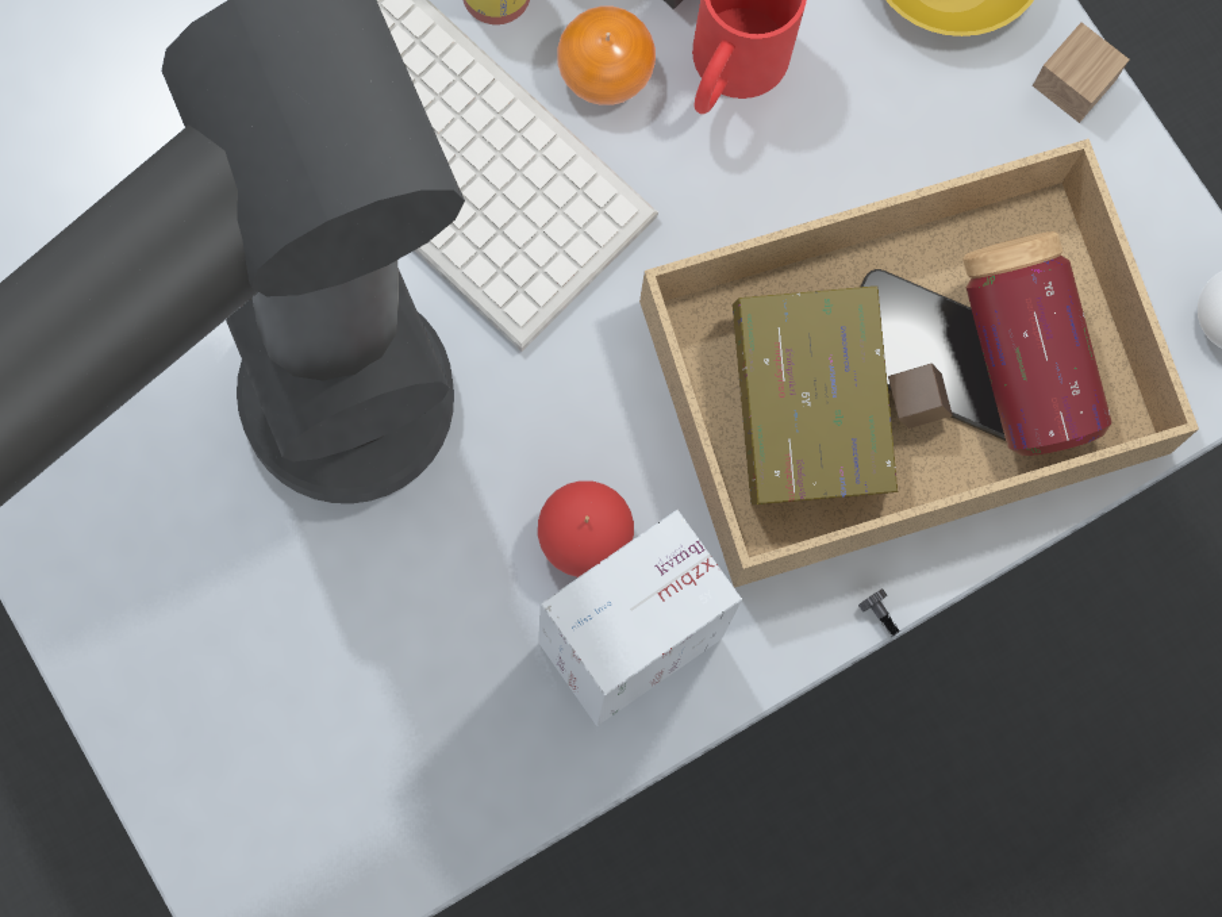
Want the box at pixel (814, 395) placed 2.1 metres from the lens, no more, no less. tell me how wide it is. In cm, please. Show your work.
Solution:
Depth ≈ 168.5 cm
Opposite edges: (741, 402), (887, 388)
Apparent size = sqrt((887 - 741)^2 + (402 - 388)^2) = 147 px
Focal length ≈ 2670 px
True size = depth * apparent size / focal length = 168.5 * 147 / 2670 = 9.3 cm
